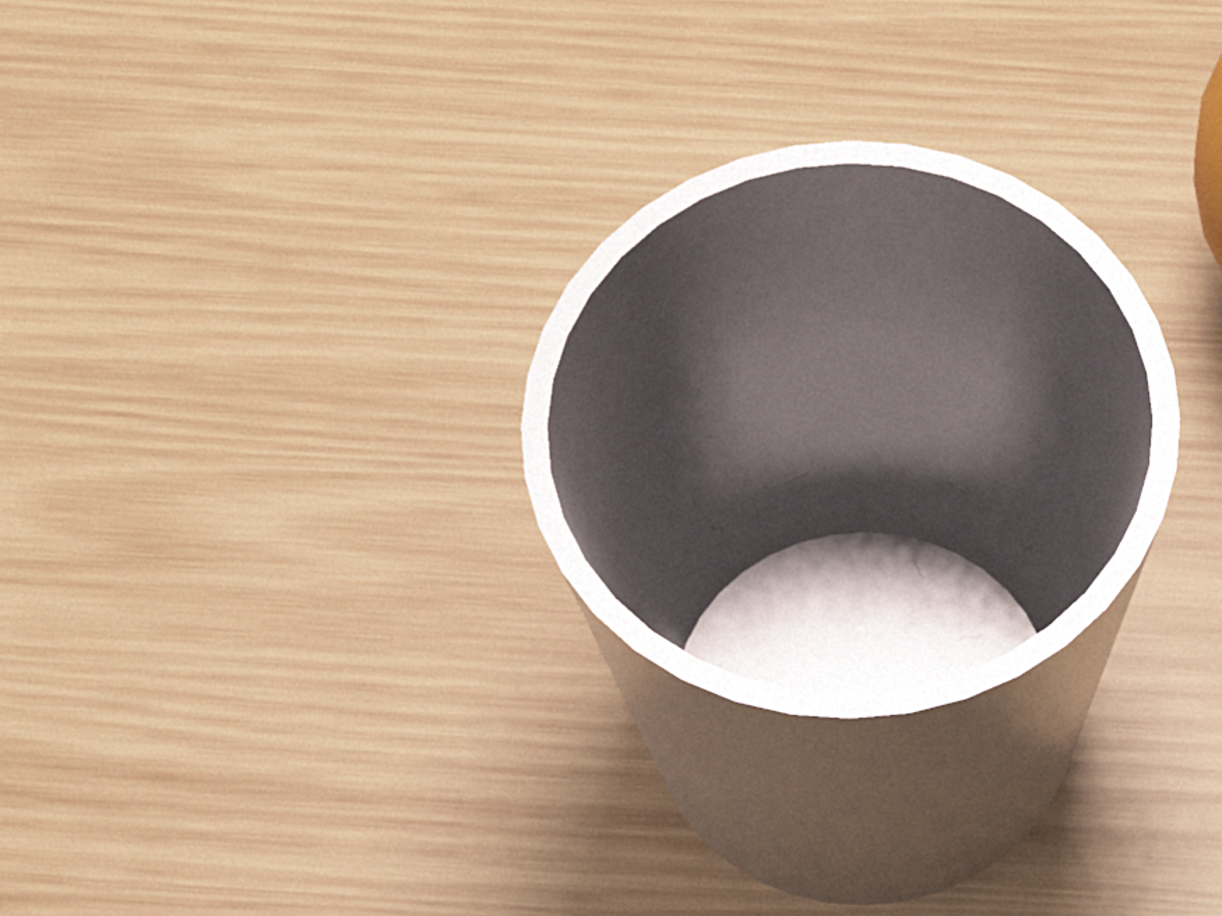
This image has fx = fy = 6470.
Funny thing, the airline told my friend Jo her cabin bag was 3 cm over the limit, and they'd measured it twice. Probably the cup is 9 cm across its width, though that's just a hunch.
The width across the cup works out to 7.6 cm.
